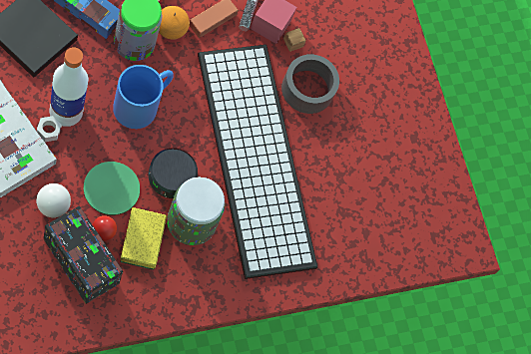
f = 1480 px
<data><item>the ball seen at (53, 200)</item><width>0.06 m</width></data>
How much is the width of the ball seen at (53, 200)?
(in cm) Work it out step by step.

Physical size = 6.0 cm (your figure)
Answer: 6.0 cm
